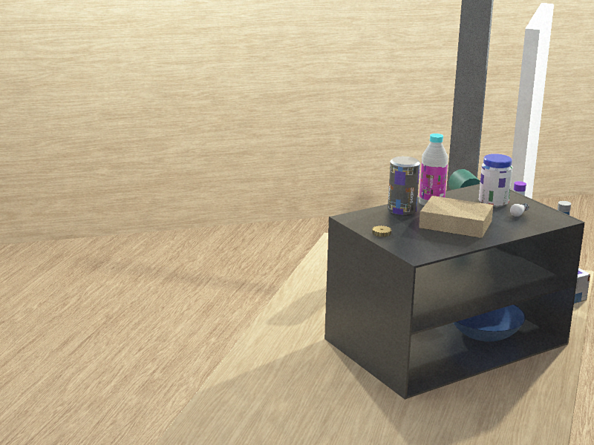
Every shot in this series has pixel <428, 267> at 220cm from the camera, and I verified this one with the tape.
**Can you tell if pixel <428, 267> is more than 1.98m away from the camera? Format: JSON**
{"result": true}

